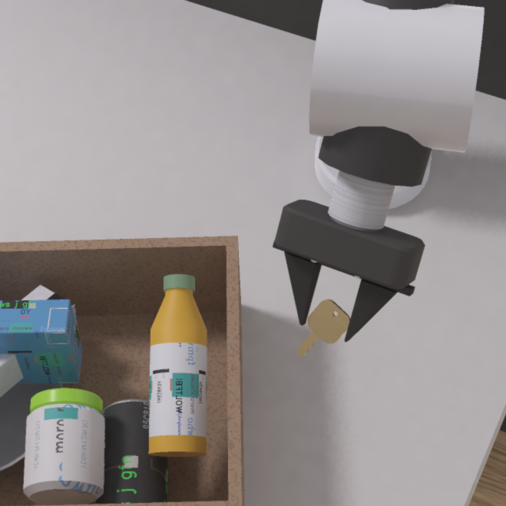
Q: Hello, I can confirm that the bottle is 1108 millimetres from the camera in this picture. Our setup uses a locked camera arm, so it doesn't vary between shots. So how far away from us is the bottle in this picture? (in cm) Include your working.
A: Distance ≈ 110.8 cm (your figure)
So the depth is 110.8 cm.
